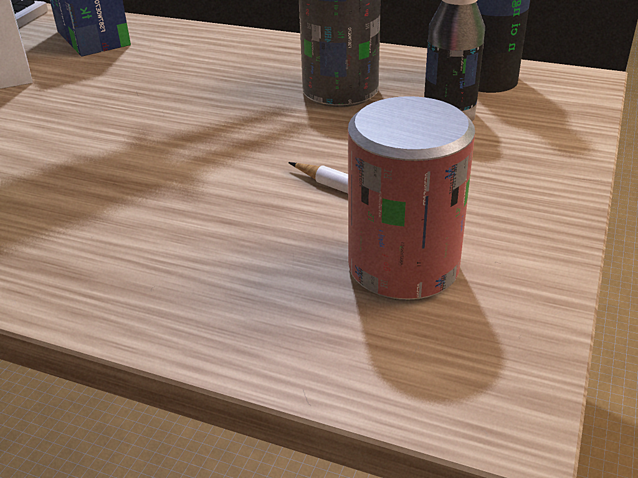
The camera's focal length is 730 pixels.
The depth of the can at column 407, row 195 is 413 millimetres.
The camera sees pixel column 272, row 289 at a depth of 477 millimetres.
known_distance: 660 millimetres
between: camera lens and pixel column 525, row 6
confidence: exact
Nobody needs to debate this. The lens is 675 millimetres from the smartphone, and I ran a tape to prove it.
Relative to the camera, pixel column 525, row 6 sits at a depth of 660 millimetres.
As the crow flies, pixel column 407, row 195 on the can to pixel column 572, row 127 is 295 millimetres.
